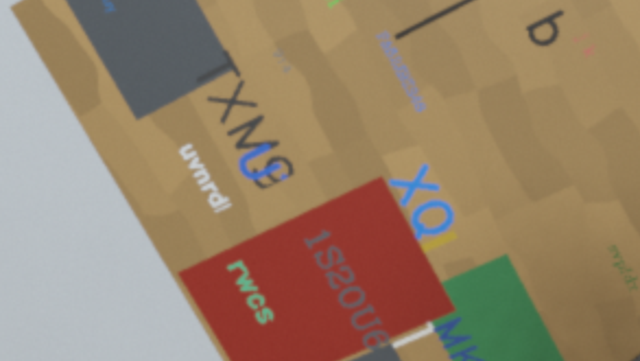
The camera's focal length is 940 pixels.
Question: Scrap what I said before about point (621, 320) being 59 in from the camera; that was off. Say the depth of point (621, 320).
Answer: About 11.8 in.

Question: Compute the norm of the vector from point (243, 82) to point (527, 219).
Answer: 4 in

